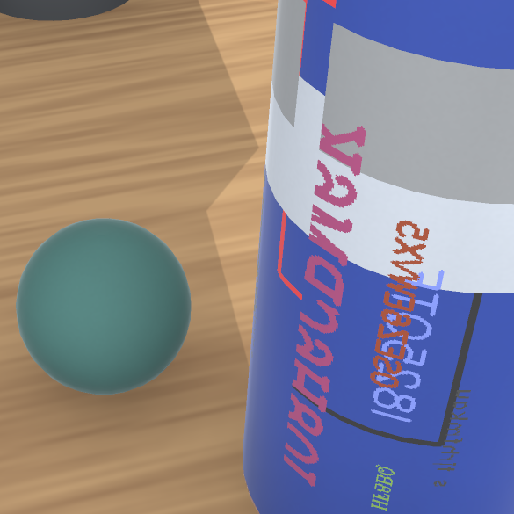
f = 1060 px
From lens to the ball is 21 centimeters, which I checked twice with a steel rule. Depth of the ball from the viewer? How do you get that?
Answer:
Distance: about 21.0 cm (as stated)
There's nothing to calculate: the depth is 21.0 cm.
